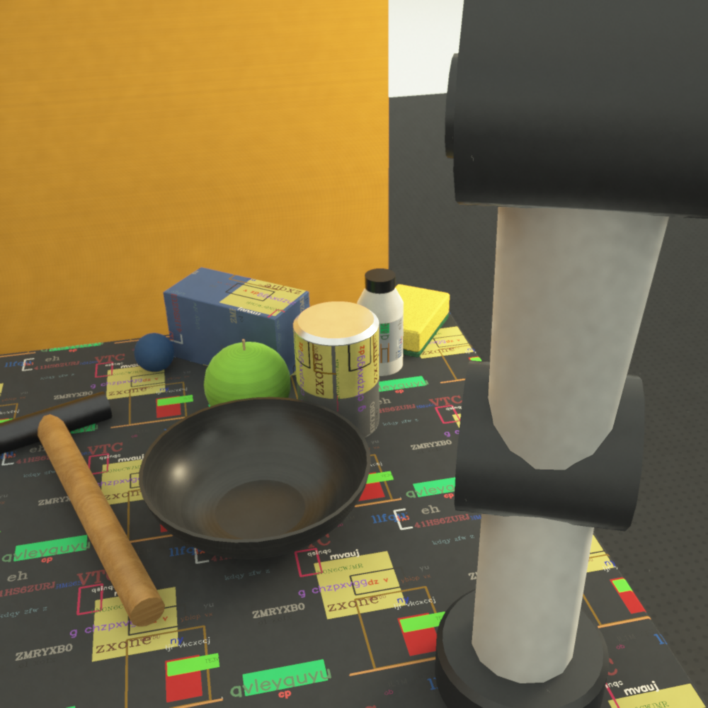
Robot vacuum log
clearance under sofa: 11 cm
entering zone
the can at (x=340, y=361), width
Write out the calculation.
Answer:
Distance from the camera ≈ 74.9 cm
Opposite edges: (296, 370), (379, 369)
Apparent span = √((379 − 296)² + (370 − 369)²) = 83 px
Focal length ≈ 860 px
Actual span = distance from the camera × apparent span / focal length = 74.9 × 83 / 860 = 7.2 cm
